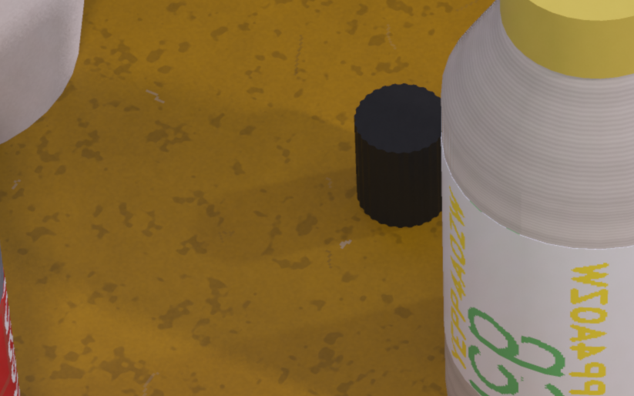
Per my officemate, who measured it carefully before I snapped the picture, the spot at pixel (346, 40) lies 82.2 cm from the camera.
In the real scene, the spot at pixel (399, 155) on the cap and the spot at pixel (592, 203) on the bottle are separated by 8.5 cm, point to point.
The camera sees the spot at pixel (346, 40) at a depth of 82.2 cm.
